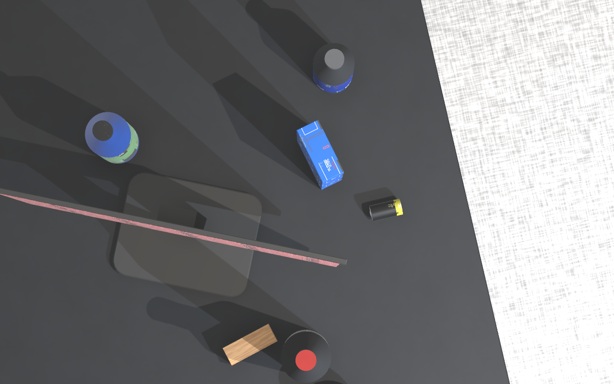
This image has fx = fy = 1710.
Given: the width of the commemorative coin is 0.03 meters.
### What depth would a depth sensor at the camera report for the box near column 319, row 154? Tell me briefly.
2.58 meters.

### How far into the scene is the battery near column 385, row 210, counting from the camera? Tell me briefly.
Somewhere near 2.73 meters.

